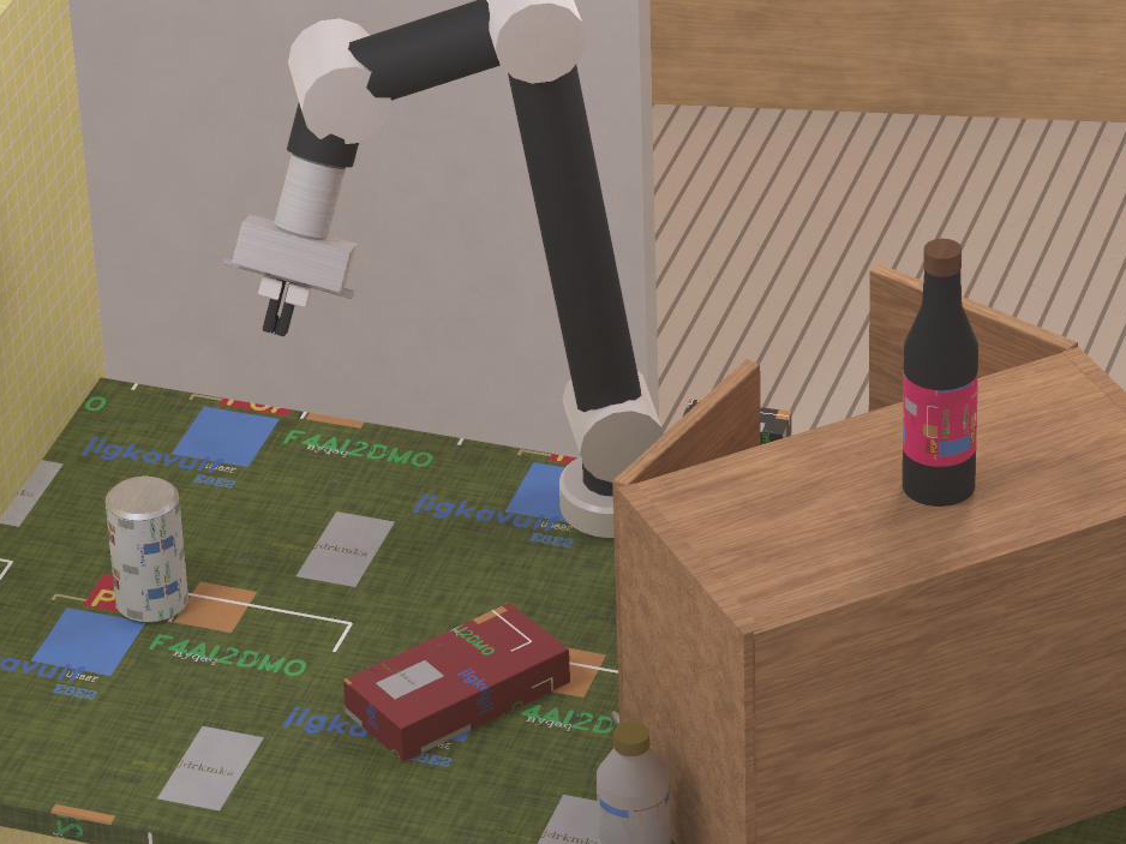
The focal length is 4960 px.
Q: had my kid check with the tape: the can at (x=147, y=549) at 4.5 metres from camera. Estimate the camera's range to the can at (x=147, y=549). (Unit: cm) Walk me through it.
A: Distance from the camera ~ 450.0 cm (given)
There's nothing to calculate: the depth is 450.0 cm.
